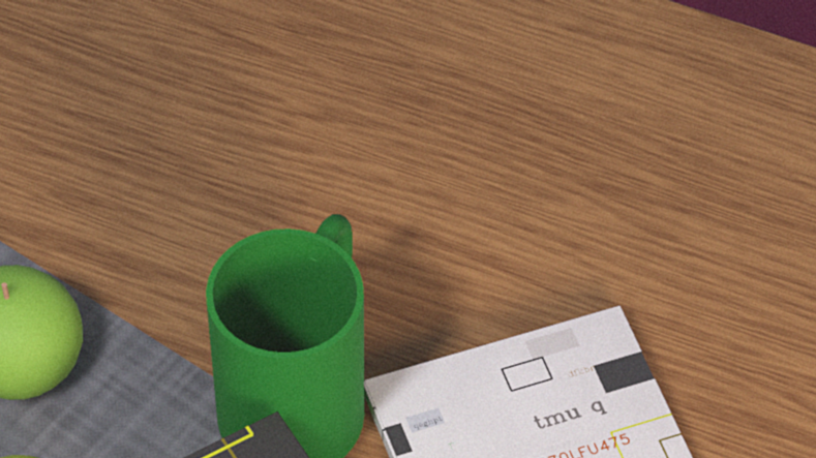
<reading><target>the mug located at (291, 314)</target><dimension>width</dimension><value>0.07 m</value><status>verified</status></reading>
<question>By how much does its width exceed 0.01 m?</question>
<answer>Going by the figure you gave, it's 0.06 m.</answer>
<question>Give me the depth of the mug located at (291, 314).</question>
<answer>1.32 m.</answer>
